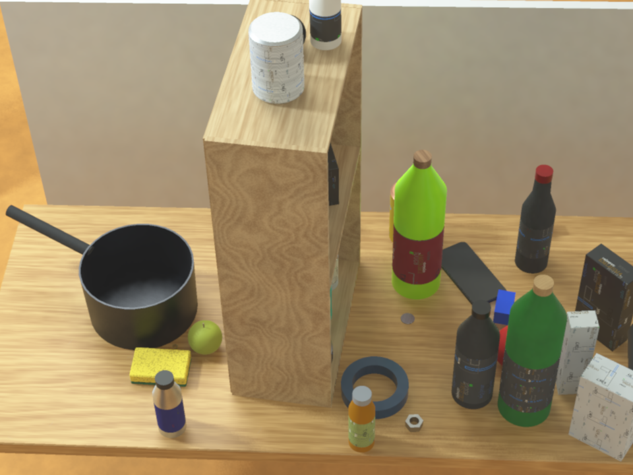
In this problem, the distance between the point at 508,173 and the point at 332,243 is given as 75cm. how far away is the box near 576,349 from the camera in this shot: 229cm.
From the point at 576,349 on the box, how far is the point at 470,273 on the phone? 35cm.
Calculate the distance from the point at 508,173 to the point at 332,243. 75cm.
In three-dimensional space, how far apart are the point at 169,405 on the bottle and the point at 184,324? 25cm.
